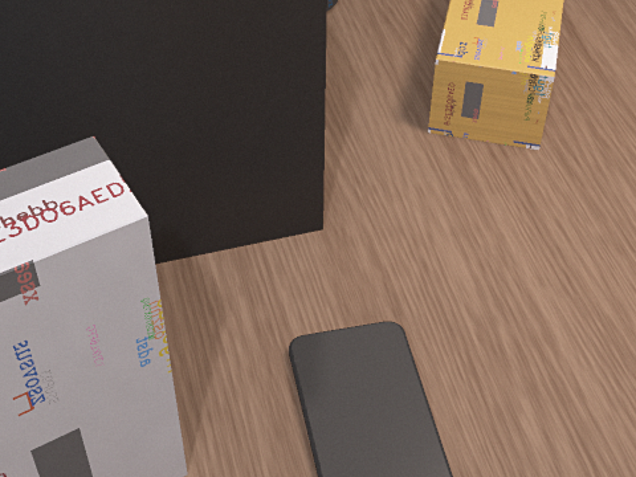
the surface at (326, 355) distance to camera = 26 inches.
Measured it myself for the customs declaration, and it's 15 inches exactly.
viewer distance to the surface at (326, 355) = 15 inches.
